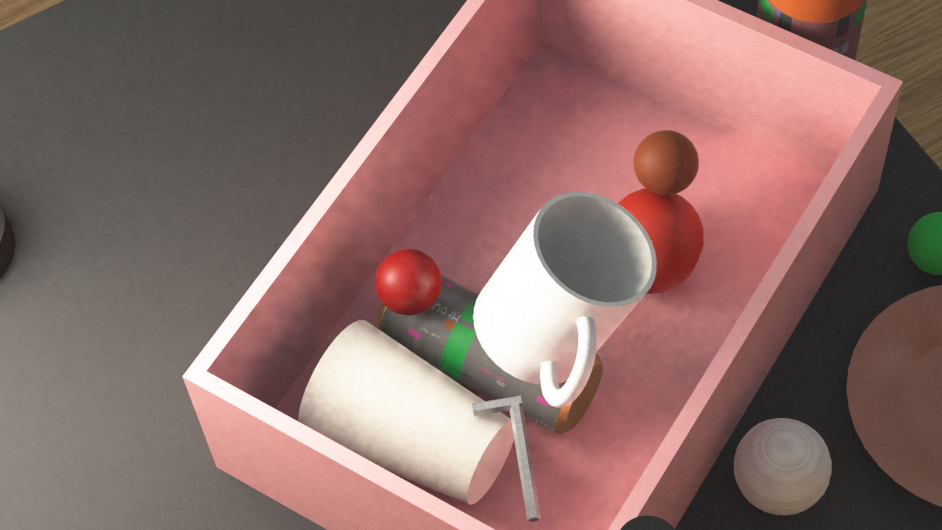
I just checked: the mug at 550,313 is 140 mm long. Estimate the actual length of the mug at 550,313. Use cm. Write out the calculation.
Physical size = 14.0 cm (as stated)
There's nothing to calculate: the length is 14.0 cm.
